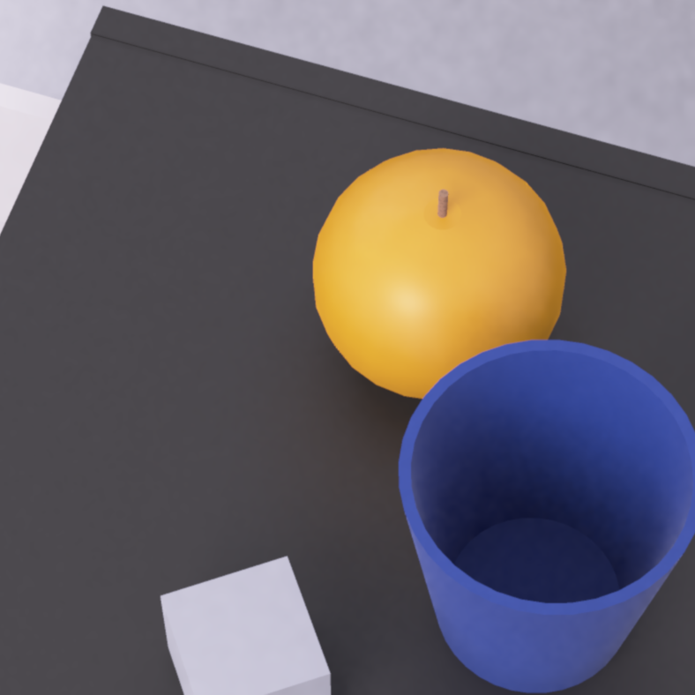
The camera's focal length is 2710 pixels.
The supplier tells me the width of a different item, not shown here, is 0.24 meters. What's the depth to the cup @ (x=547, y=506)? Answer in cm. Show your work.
True span ≈ 7.3 cm
Opposite edges: (410, 421), (658, 589)
Span in the image = √((658 - 410)² + (589 - 421)²) = 300 px
Depth = focal length · true span / span in the image = 2710 · 7.3 / 300 = 65.9 cm
